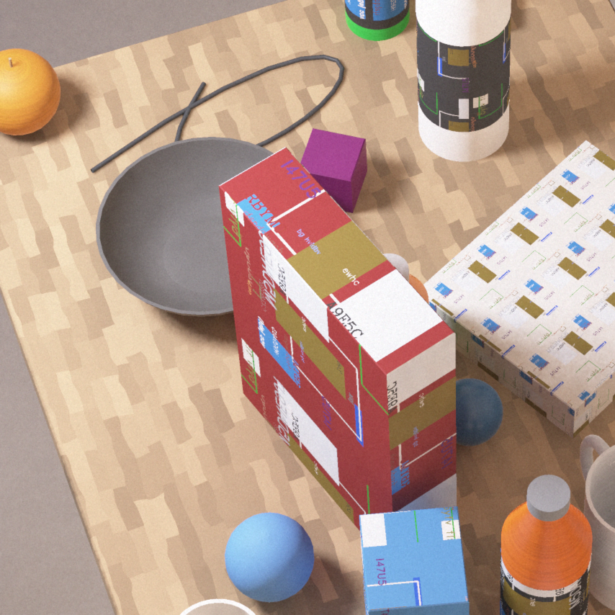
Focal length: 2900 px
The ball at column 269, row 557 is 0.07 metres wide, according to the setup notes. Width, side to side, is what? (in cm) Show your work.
Actual size: about 7.0 cm (your figure)
So the width is 7.0 cm.
